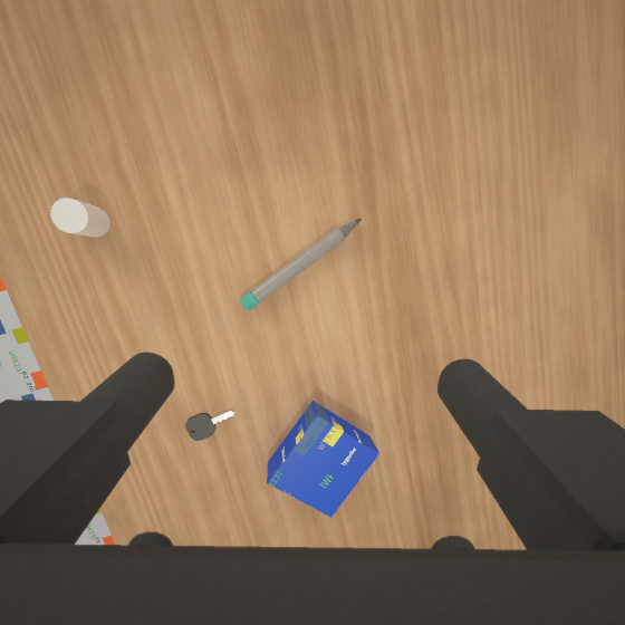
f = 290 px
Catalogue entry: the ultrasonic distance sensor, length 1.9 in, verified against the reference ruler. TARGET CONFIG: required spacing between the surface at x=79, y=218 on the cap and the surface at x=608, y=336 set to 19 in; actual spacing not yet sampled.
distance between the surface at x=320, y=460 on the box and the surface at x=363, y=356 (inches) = 4.4
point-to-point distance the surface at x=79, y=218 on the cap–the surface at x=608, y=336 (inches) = 22.1
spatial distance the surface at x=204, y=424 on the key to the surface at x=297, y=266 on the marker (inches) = 7.3
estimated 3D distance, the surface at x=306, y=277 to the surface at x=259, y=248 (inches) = 2.1
